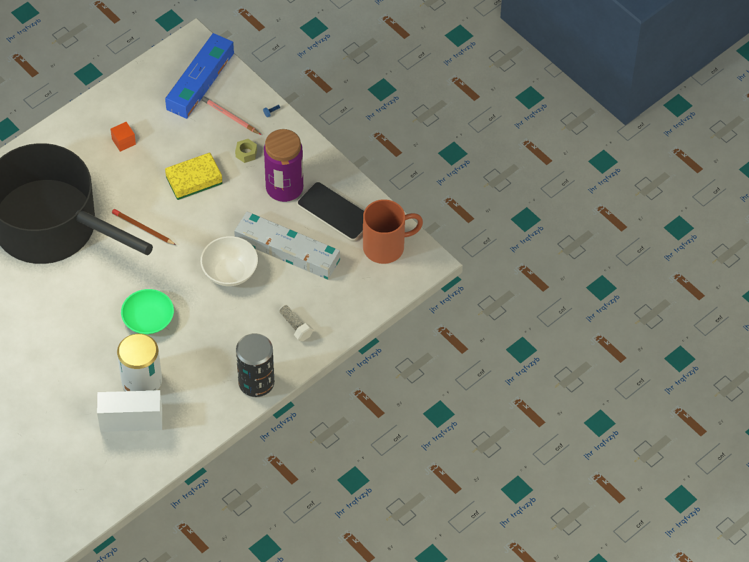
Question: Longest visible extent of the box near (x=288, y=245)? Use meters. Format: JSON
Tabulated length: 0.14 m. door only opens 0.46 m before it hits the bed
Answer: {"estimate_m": 0.14}

